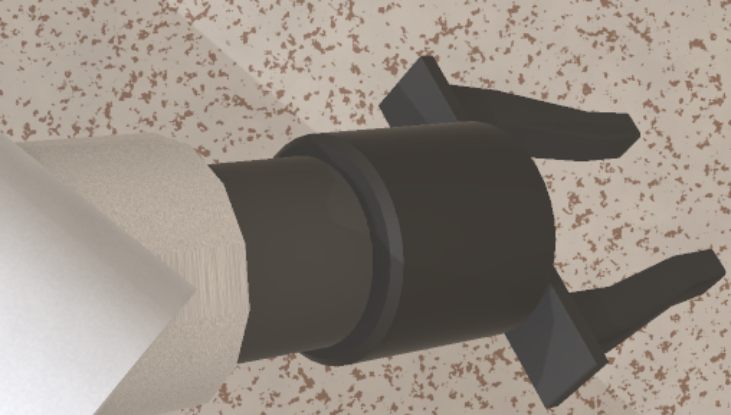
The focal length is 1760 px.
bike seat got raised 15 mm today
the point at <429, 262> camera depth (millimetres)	444
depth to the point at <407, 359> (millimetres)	1483
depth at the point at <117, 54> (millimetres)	1469
